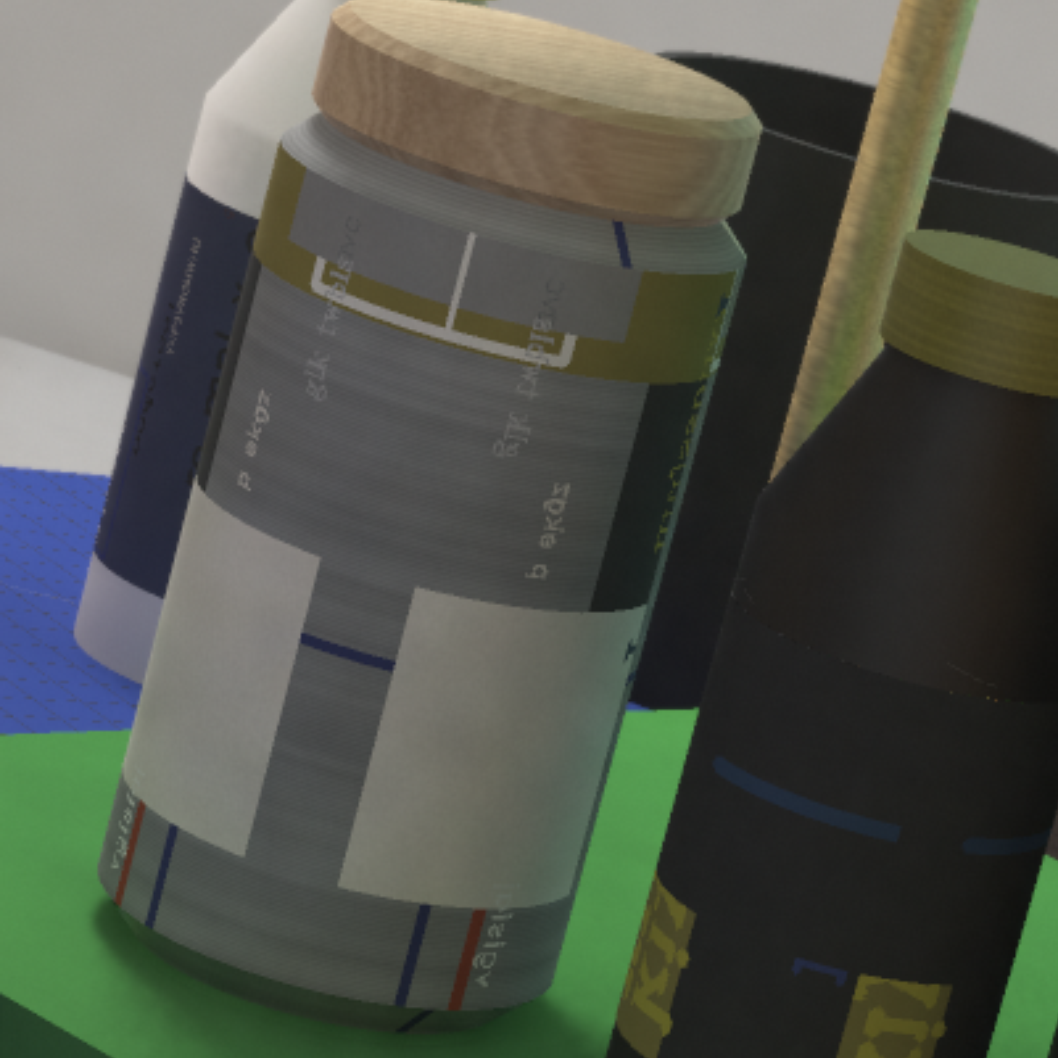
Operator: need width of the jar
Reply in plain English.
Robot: Approximately 64 millimetres.
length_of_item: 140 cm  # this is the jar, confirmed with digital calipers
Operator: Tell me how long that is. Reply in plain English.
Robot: About 139 millimetres, going by the photo. Is 140 cm a typo?
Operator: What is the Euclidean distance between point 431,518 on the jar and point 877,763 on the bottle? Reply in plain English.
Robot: Roughly 71 millimetres in a straight line.
